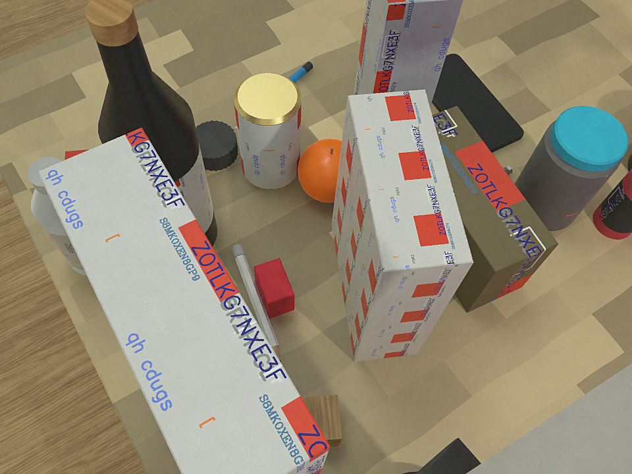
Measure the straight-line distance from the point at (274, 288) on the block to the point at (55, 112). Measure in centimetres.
36.2 centimeters.
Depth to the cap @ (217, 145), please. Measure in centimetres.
68.2 centimeters.
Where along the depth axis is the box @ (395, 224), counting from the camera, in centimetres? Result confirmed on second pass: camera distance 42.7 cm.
42.7 centimeters.
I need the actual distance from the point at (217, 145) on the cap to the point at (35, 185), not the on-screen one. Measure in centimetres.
22.3 centimeters.
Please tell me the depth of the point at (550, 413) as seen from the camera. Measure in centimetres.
58 centimeters.
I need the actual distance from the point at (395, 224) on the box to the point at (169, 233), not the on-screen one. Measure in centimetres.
17.3 centimeters.
